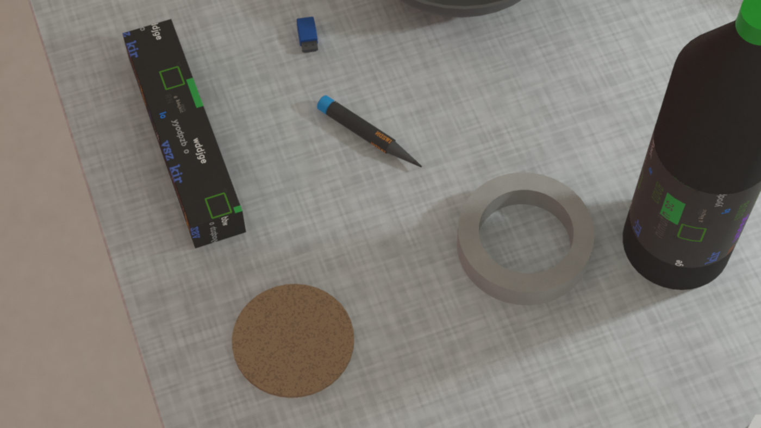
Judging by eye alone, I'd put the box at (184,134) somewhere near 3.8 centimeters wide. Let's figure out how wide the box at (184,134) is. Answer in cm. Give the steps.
Distance from the camera ≈ 119.8 cm
Edges: (158, 141), (210, 123)
Size in pixels = √((210 − 158)² + (141 − 123)²) = 55 px
Focal length ≈ 1460 px
Real size = distance from the camera × size in pixels ÷ focal length = 119.8 × 55 ÷ 1460 = 4.5 cm
